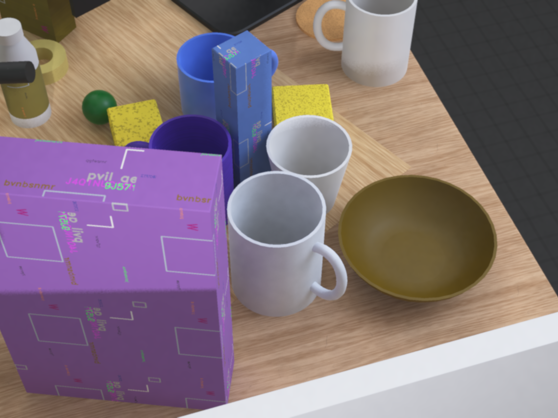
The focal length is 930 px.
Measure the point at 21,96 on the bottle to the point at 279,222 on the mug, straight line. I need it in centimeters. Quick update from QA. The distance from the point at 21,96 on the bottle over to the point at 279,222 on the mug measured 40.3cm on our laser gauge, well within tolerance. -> As the crow flies, the point at 21,96 on the bottle to the point at 279,222 on the mug is 40.3cm.
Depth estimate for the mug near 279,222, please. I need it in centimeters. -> The scene depth at the mug near 279,222 is 113.6cm.
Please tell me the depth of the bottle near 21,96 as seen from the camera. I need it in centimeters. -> The scene depth at the bottle near 21,96 is 125.2cm.
